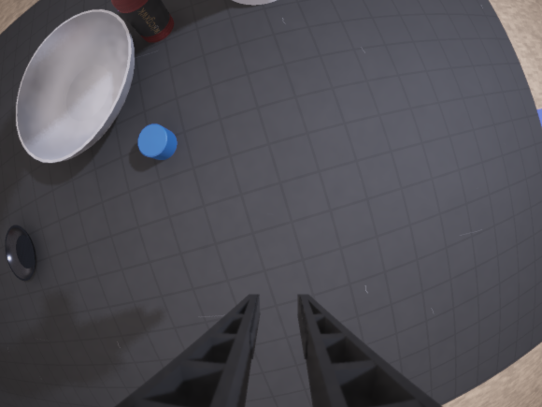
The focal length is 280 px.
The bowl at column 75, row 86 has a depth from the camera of 10.7 inches.
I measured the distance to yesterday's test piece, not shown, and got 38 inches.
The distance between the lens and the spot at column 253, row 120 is 10.6 inches.
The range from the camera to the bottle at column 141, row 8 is 8.1 inches.
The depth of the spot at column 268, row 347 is 10.8 inches.
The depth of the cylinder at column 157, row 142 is 9.6 inches.
